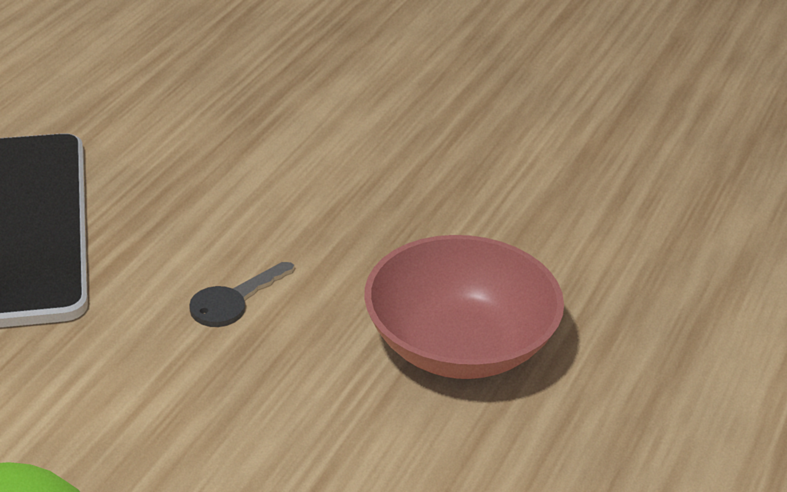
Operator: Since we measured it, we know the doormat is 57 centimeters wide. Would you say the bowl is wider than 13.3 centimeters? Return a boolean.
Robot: False
